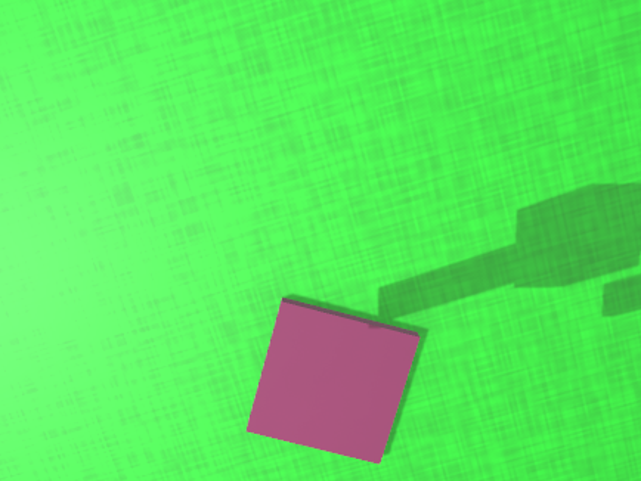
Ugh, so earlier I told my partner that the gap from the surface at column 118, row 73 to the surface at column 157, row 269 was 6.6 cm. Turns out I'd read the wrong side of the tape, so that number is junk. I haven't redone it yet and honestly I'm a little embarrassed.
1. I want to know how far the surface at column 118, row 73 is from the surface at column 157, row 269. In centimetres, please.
7 cm
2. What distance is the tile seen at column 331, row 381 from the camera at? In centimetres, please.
22.8 cm
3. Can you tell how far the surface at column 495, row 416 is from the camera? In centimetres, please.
23.8 cm
